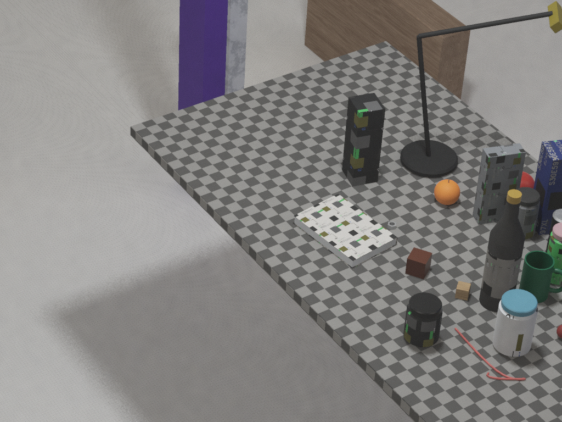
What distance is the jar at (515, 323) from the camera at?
3.51m
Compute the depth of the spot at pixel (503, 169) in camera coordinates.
3.84m
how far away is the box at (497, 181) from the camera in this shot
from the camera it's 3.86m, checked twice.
3.86m
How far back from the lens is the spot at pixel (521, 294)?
3.54m
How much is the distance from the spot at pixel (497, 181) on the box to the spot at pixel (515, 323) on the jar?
0.46m
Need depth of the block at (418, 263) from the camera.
3.74m
